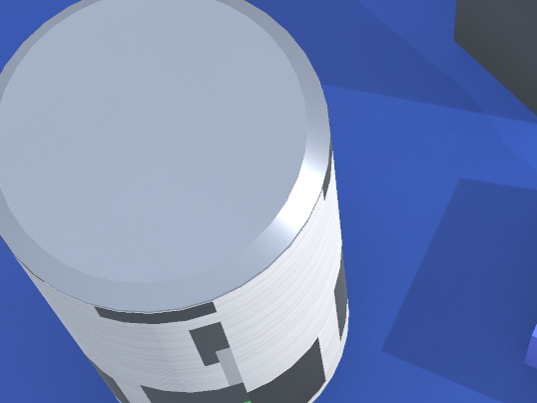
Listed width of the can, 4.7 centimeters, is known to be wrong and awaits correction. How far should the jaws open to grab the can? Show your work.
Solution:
Distance ≈ 29.3 cm
Edge pixels: (51, 305), (326, 107)
Span in the image = √((326 - 51)² + (305 - 107)²) = 339 px
Focal length ≈ 1560 px
Physical span = distance × span in the image / focal length = 29.3 × 339 / 1560 = 6.4 cm
